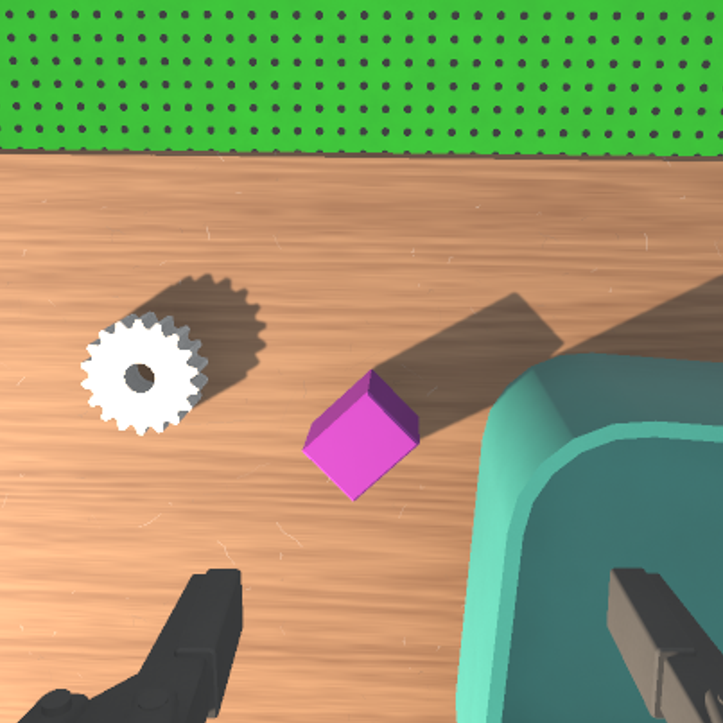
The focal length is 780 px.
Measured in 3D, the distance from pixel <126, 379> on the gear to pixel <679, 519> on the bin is 9.2 inches.
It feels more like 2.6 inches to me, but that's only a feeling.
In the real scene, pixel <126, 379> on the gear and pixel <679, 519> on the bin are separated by 9.2 inches, point to point.
